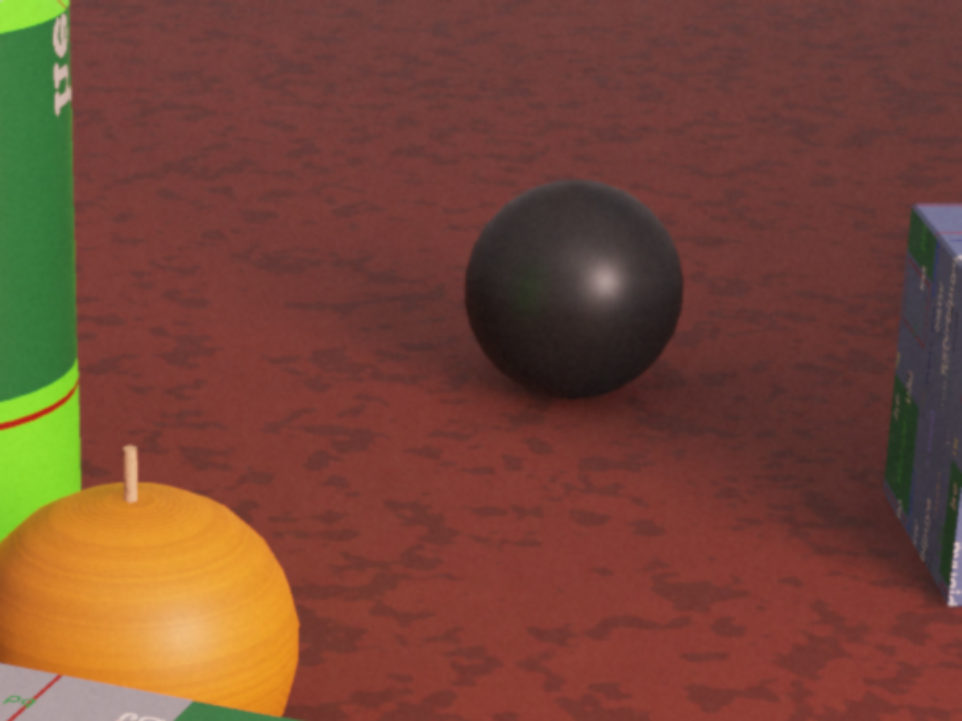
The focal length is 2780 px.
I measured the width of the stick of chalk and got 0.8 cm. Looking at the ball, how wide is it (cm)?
Probably around 5.5 cm.

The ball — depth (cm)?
It's 69.7 cm away.

